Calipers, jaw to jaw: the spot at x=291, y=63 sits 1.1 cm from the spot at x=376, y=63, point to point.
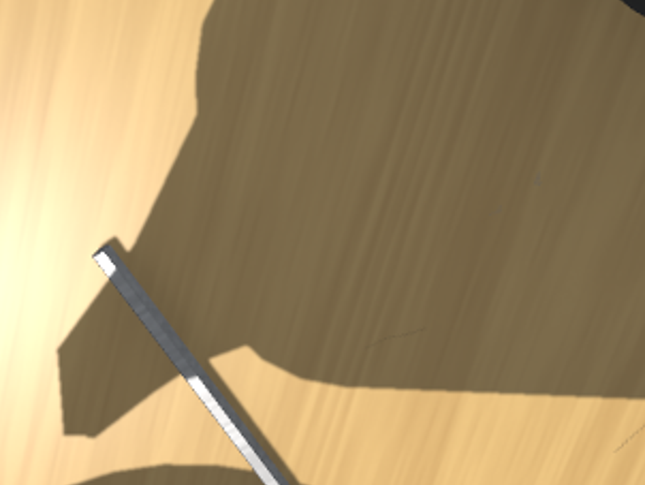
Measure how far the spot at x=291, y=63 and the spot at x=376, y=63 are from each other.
1.1 cm

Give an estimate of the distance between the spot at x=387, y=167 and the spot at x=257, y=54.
2.3 cm

